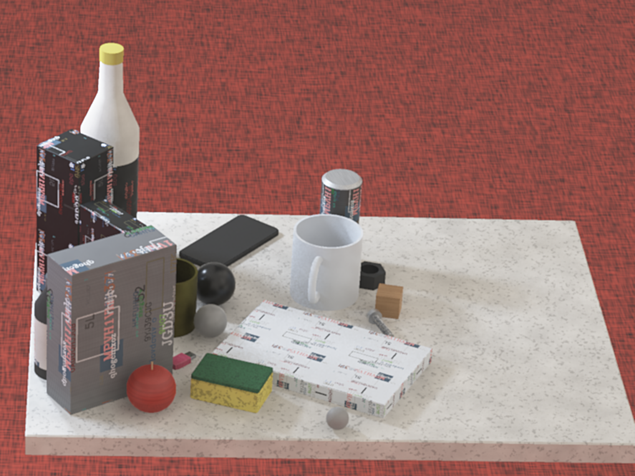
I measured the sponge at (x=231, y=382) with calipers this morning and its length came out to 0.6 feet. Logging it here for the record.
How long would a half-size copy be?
0.3 feet.
